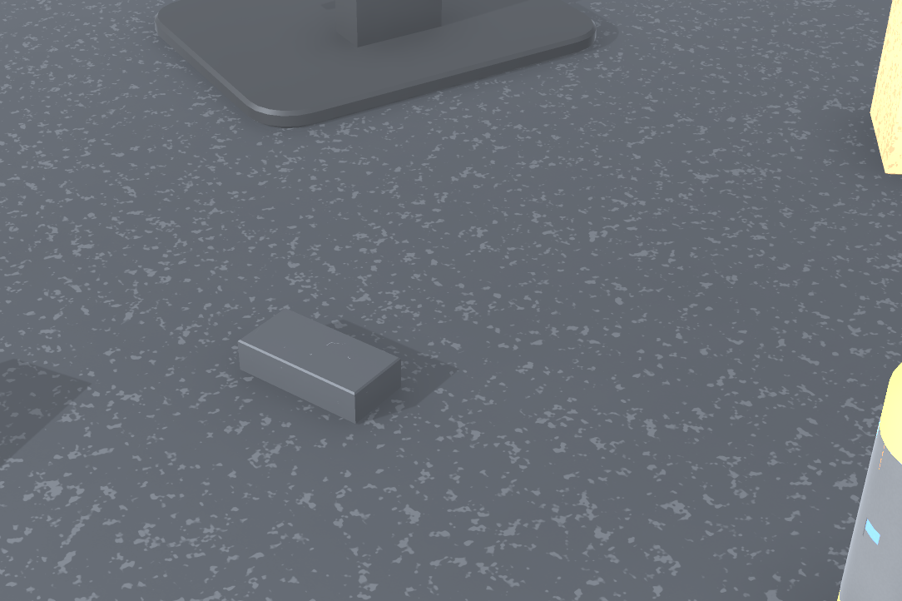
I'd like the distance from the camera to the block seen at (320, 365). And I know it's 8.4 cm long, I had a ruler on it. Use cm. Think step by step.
True size ≈ 8.4 cm (from the question)
Opposite edges: (248, 333), (388, 395)
Size in the image = sqrt((388 - 248)^2 + (395 - 333)^2) = 153 px
Focal length ≈ 1480 px
Distance = focal length * true size / size in the image = 1480 * 8.4 / 153 = 81.3 cm
